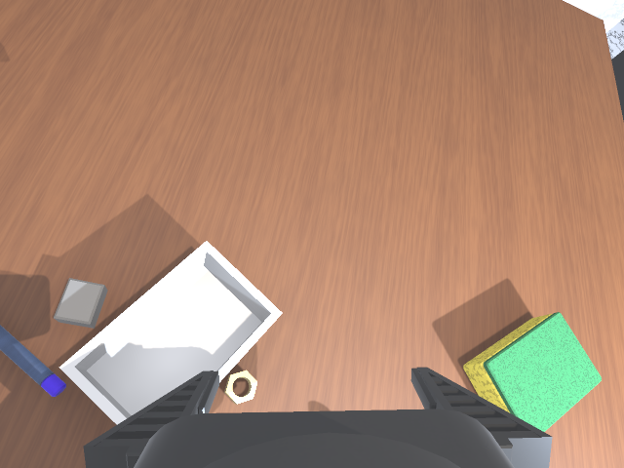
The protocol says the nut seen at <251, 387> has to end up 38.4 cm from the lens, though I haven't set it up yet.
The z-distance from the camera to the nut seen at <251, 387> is 27.7 cm.
